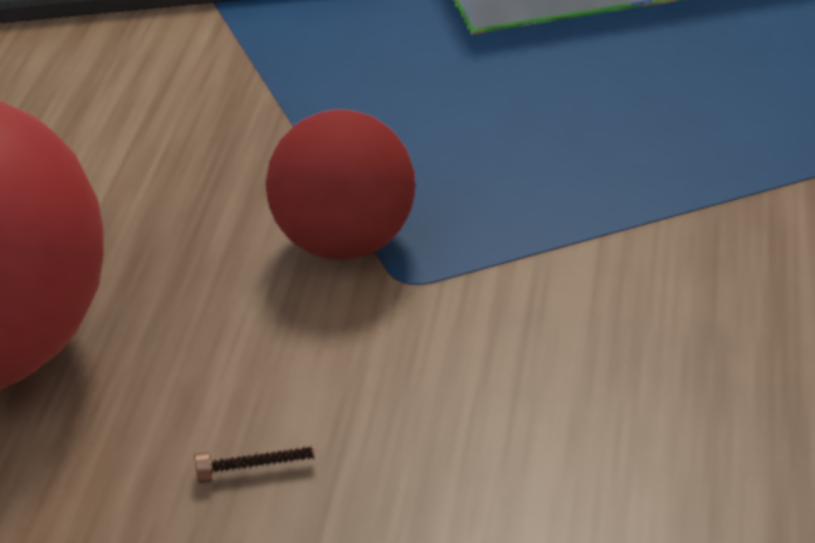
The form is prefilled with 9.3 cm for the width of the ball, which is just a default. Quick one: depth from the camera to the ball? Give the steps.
Actual size ≈ 4.1 cm
Edges: (266, 184), (414, 184)
Apparent size = 414 - 266 = 148 px
Focal length ≈ 1910 px
Depth = focal length × actual size / apparent size = 1910 × 4.1 / 148 = 52.9 cm
